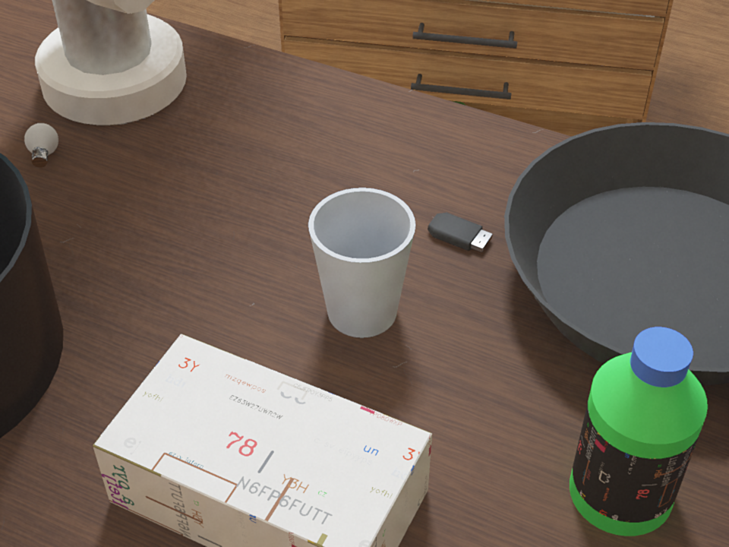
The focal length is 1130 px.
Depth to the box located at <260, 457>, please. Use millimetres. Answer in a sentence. The distance between the lens and the box located at <260, 457> is 628 millimetres.
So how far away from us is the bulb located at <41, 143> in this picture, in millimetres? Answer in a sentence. The depth of the bulb located at <41, 143> is 876 millimetres.
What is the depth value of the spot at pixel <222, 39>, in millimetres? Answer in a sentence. The scene depth at the spot at pixel <222, 39> is 1005 millimetres.
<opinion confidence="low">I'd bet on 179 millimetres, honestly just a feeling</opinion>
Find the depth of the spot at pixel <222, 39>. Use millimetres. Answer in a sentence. The spot at pixel <222, 39> sits 1005 millimetres from the camera.
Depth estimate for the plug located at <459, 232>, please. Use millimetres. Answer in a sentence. Measured from the camera, the plug located at <459, 232> is 824 millimetres away.
